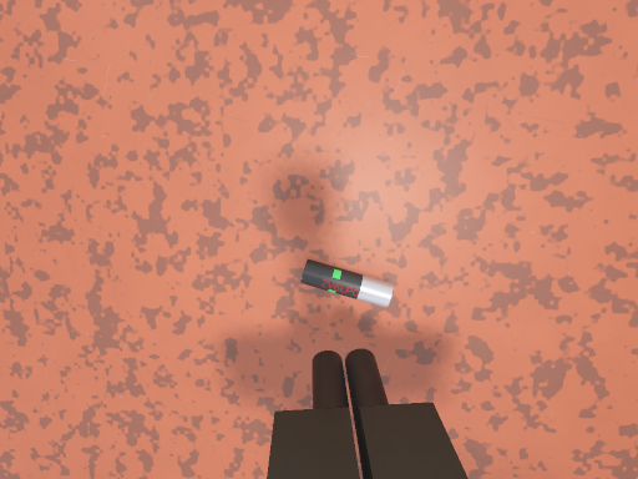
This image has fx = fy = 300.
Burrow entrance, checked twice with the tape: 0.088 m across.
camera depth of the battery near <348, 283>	0.163 m
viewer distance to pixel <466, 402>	0.181 m
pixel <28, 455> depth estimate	0.213 m
